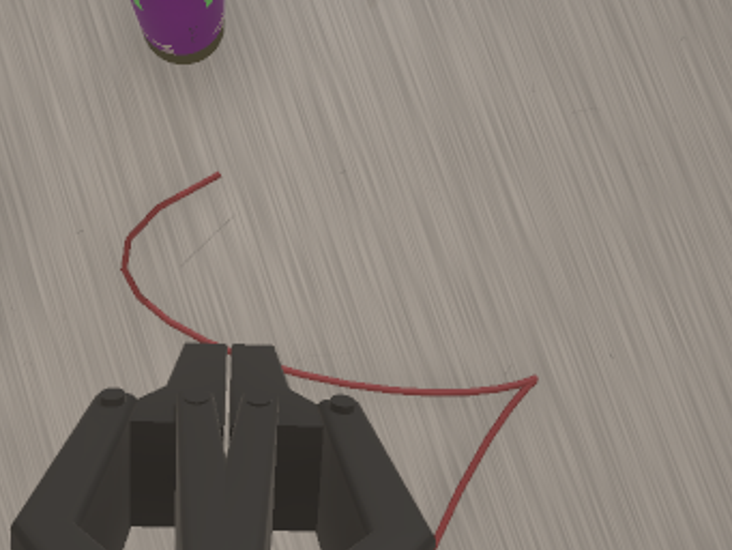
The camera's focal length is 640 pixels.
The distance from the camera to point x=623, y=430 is 36.2 cm.
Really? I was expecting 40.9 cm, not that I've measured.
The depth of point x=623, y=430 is 36.2 cm.
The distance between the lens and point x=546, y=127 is 35.7 cm.
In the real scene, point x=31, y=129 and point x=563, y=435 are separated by 31.3 cm, point to point.
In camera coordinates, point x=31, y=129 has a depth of 30 cm.
